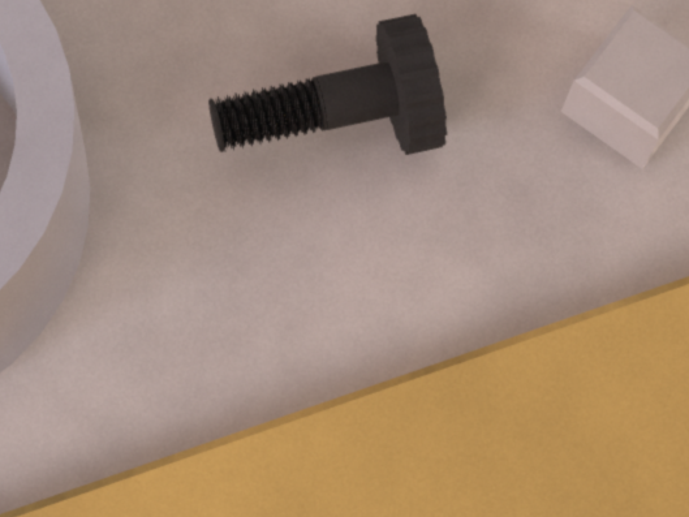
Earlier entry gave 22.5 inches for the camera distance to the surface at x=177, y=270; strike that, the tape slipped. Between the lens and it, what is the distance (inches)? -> 18.2
